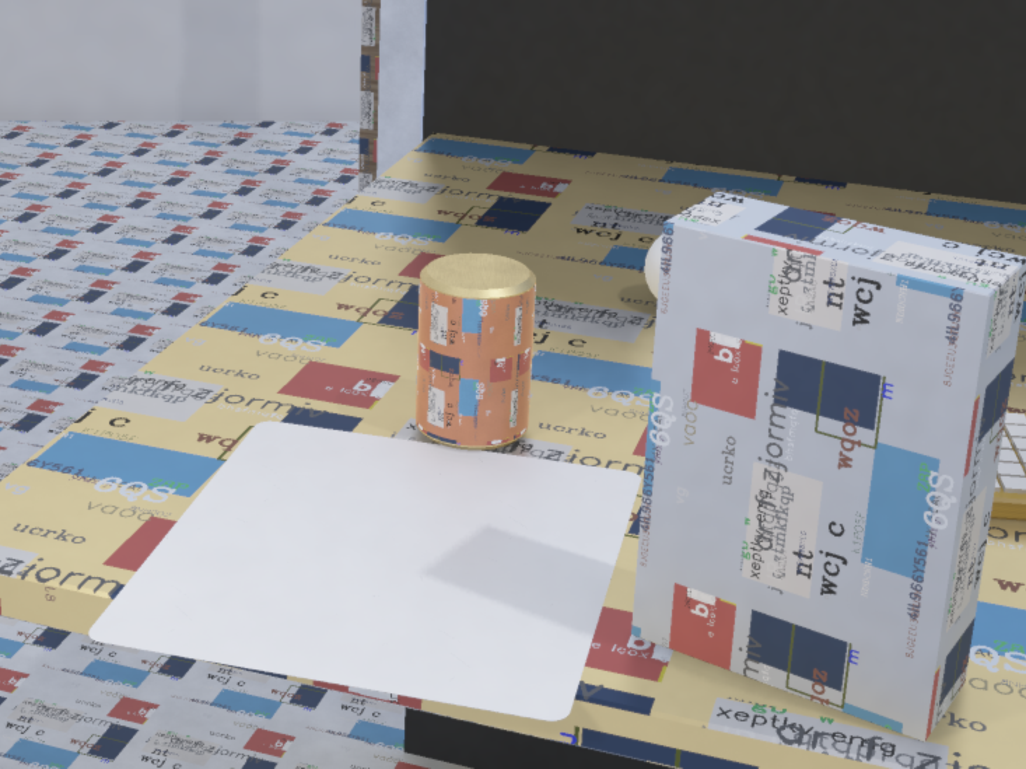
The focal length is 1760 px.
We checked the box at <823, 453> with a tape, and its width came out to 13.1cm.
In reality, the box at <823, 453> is 13.1cm wide.
